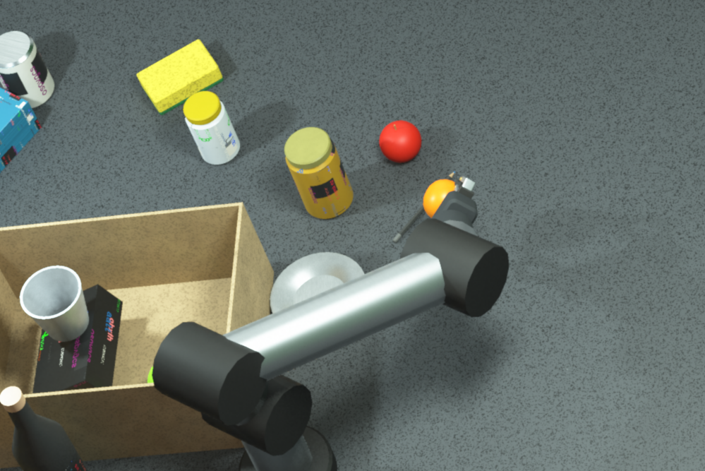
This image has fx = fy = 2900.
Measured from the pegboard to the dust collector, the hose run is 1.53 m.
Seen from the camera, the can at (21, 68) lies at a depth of 4.47 m.
